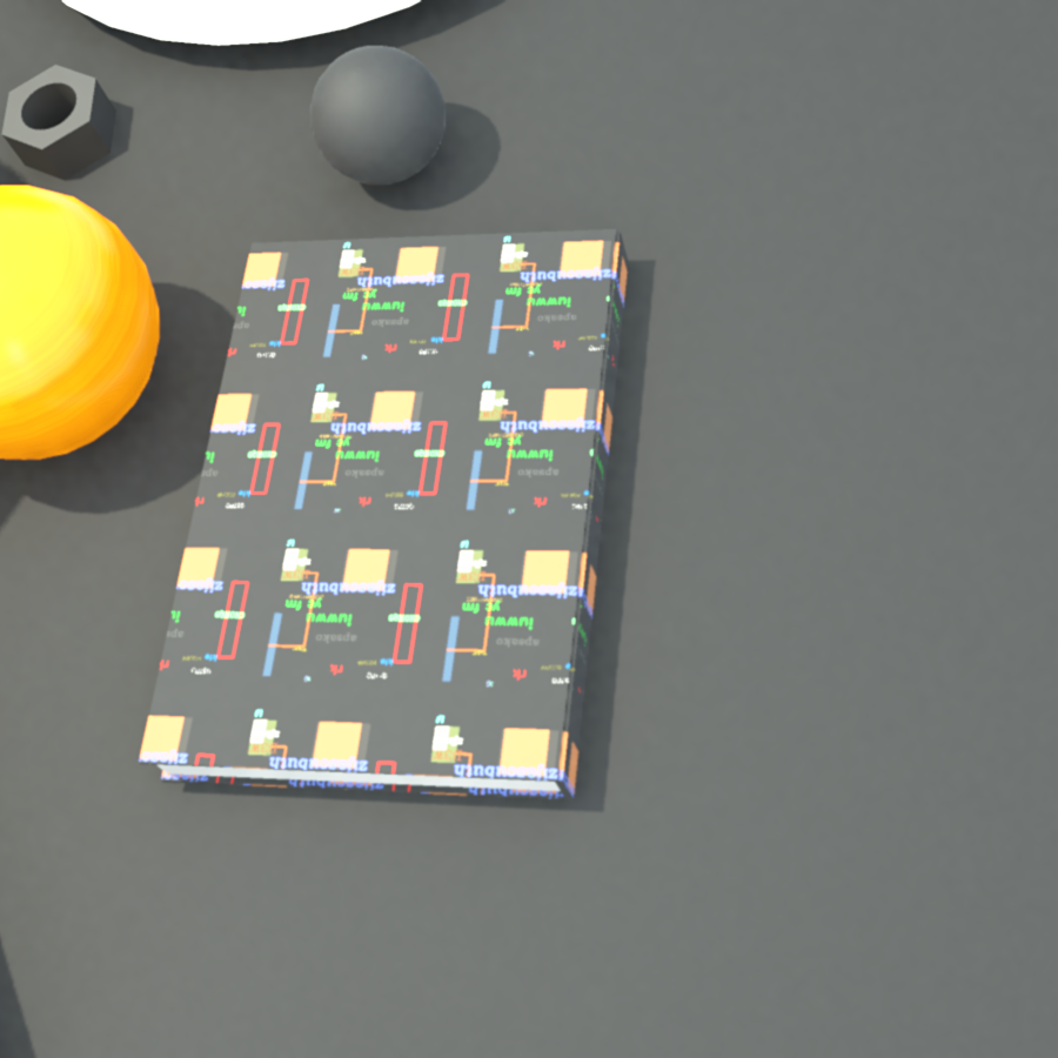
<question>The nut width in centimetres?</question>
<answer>~3.6 cm.</answer>
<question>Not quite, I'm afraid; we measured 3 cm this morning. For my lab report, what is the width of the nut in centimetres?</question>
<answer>3 cm.</answer>
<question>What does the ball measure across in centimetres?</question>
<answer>~3.4 cm.</answer>
